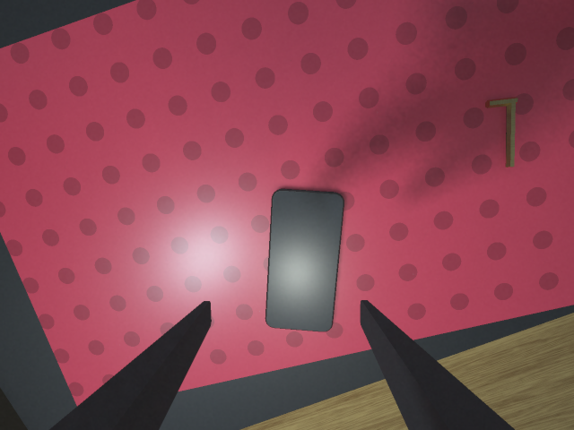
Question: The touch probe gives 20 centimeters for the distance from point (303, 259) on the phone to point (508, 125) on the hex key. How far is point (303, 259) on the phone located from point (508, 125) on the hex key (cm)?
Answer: 20 centimeters.

